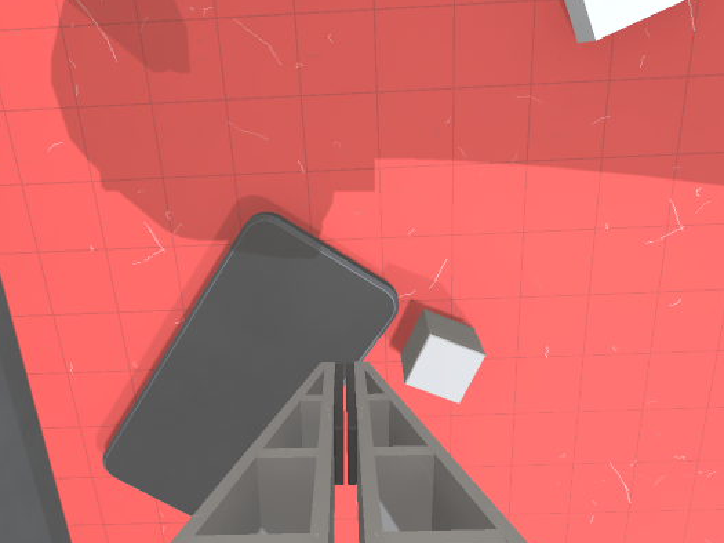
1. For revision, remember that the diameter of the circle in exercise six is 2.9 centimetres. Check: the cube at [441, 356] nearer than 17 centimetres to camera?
No.
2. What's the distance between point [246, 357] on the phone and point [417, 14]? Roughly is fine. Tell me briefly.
That's roughly 15 centimetres.
